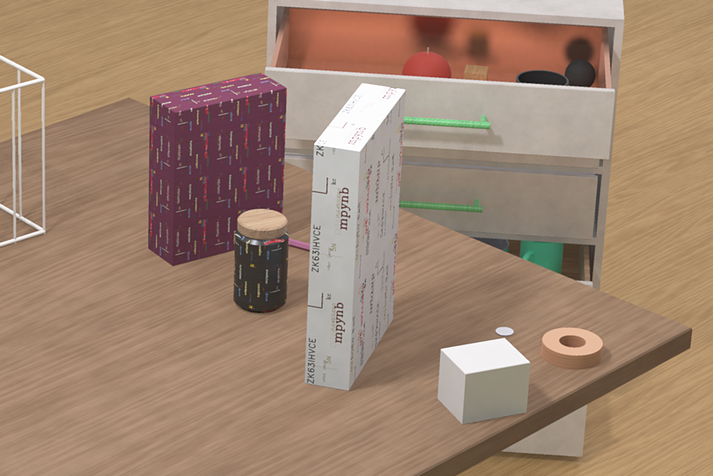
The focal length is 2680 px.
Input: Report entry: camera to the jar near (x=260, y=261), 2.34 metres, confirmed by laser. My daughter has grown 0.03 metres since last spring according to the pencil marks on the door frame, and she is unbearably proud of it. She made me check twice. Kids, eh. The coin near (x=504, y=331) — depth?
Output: roughly 2.35 metres
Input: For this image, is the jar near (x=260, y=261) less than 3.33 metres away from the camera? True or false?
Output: true
